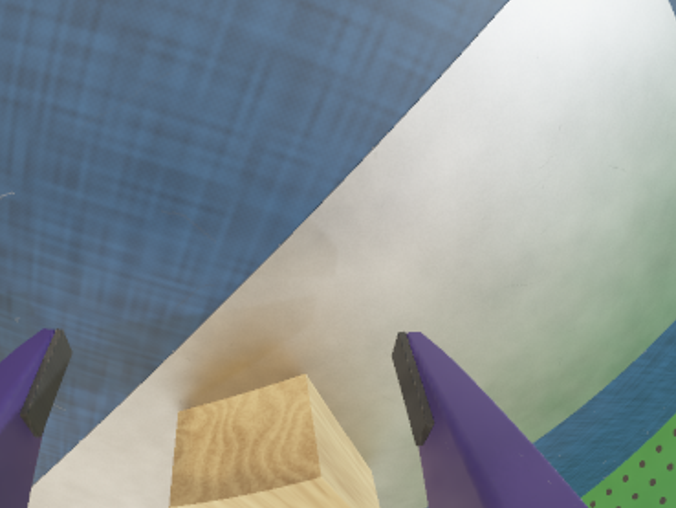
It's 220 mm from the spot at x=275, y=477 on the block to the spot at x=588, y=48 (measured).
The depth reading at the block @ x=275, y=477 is 174 mm.
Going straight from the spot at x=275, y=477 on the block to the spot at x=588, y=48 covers 220 mm.
